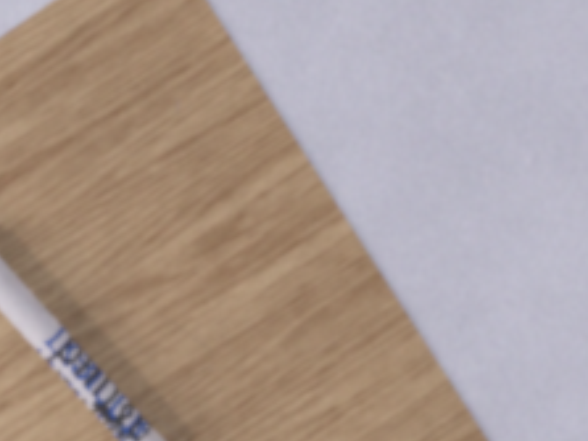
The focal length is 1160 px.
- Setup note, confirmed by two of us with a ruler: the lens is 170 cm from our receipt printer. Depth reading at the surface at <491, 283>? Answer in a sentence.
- Seen from the camera, the surface at <491, 283> lies at a depth of 45.4 cm.
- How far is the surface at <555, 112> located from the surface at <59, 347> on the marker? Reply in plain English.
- Straight-line distance, the surface at <59, 347> on the marker to the surface at <555, 112>: 20.3 cm.
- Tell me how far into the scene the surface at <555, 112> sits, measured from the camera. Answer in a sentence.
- The scene depth at the surface at <555, 112> is 44.8 cm.
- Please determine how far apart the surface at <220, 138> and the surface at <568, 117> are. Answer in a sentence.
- The 3D distance between the surface at <220, 138> and the surface at <568, 117> comes to 12.9 cm.
